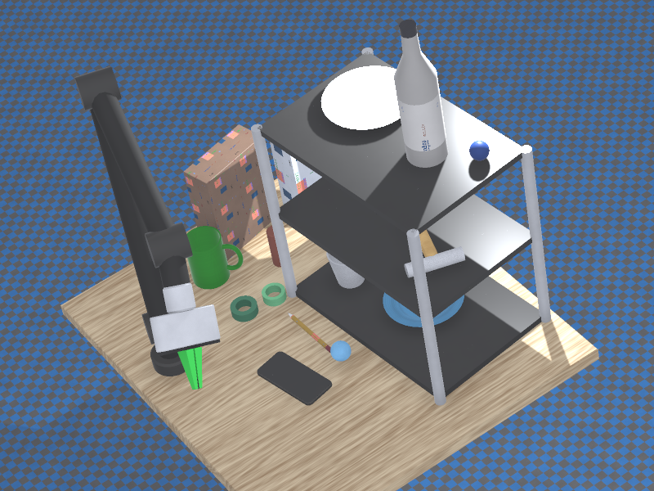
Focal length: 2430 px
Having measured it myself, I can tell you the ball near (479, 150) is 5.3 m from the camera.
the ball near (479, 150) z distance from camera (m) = 5.3
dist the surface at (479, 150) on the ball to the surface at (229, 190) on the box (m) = 0.82
